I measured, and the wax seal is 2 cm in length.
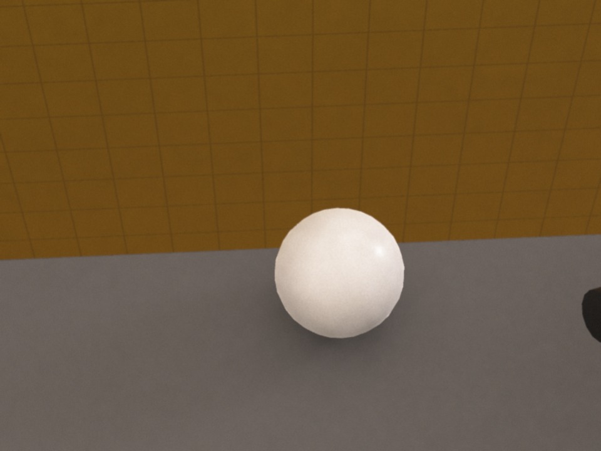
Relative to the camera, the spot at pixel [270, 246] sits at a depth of 134.6 cm.
